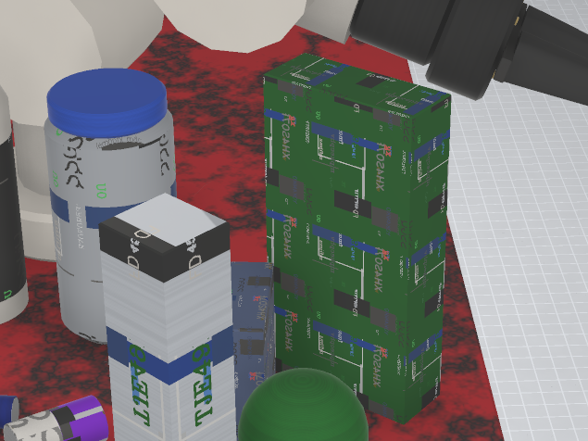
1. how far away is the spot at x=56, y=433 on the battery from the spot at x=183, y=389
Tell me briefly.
Around 147 millimeters, point to point.
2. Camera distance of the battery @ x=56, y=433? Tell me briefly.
Around 865 millimeters.
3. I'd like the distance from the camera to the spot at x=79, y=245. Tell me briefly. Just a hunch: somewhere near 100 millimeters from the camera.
It's about 943 millimeters away.
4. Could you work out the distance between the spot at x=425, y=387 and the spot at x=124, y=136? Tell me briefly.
Around 217 millimeters.
